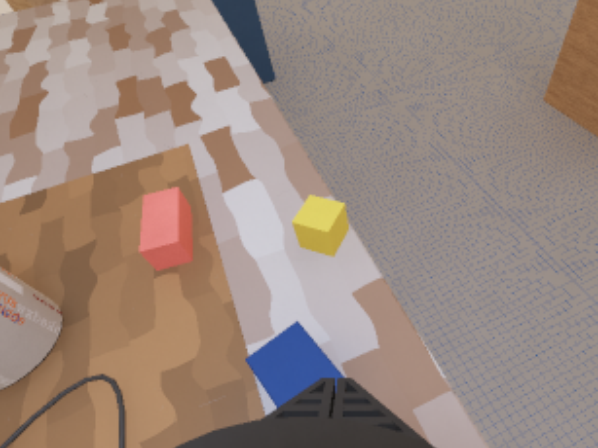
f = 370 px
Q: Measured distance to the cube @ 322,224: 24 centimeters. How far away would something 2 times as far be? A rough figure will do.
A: 48 centimeters.
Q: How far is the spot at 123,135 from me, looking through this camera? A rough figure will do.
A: About 41 centimeters.
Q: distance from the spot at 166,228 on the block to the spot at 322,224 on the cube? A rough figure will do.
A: About 11 centimeters.
